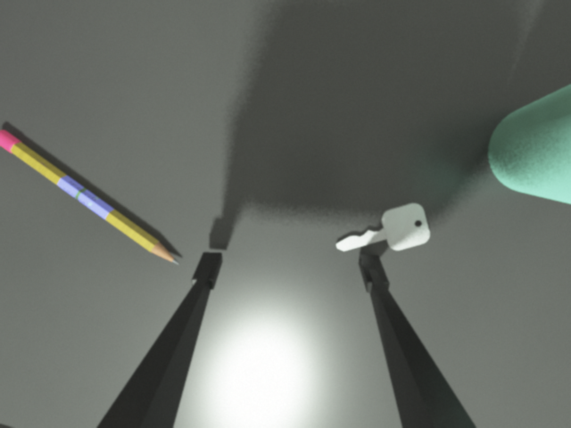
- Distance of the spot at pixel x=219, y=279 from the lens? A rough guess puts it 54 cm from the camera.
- About 20.4 cm.
